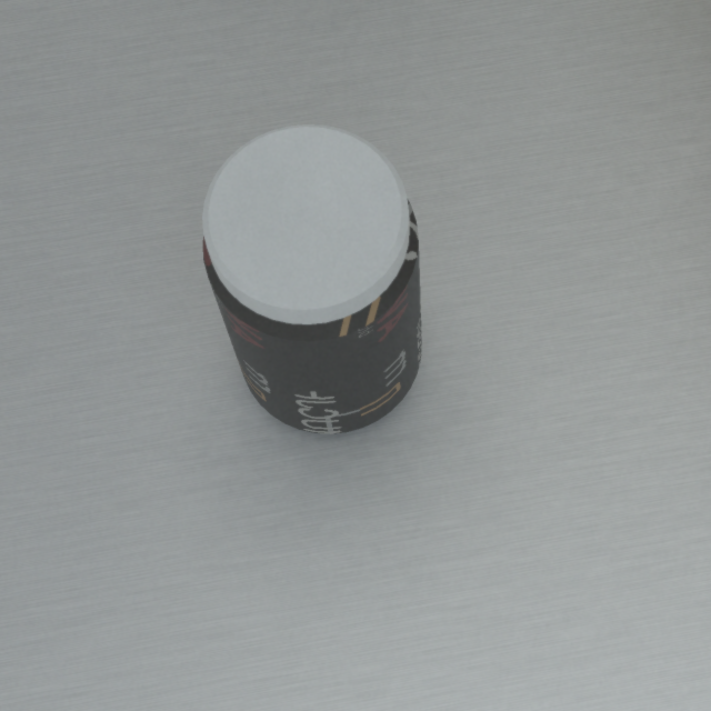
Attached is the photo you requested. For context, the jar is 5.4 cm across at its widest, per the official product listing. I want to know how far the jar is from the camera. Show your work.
Real size = 5.4 cm, as given
Edges: (211, 283), (419, 274)
Size in pixels = √((419 - 211)² + (283 - 274)²) = 208 px
Focal length ≈ 1480 px
Depth = focal length × real size / size in pixels = 1480 × 5.4 / 208 = 38.4 cm
